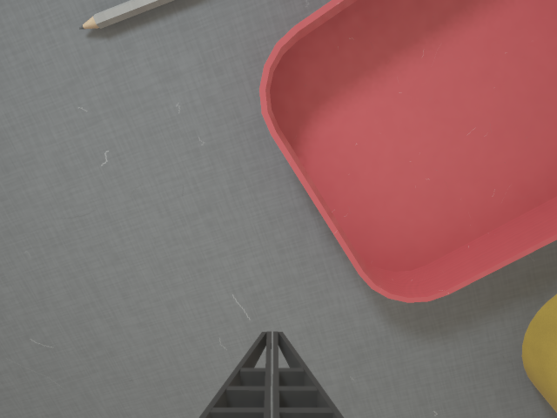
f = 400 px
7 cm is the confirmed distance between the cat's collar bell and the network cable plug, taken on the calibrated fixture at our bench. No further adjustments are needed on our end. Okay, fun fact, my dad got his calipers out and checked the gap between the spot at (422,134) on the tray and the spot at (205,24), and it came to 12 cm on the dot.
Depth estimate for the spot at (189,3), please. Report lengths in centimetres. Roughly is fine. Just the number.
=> 19
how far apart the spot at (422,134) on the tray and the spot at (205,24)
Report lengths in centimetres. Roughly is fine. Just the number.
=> 12
